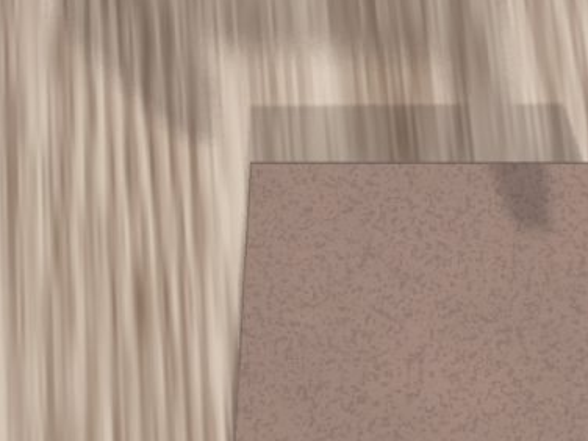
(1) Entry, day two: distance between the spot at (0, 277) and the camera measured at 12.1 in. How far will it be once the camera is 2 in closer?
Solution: 10.1 in
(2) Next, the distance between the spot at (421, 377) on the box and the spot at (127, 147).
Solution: ~5.2 in
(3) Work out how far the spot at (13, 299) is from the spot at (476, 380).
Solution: ~6.3 in
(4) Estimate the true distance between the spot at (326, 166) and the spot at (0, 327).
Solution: ~5 in
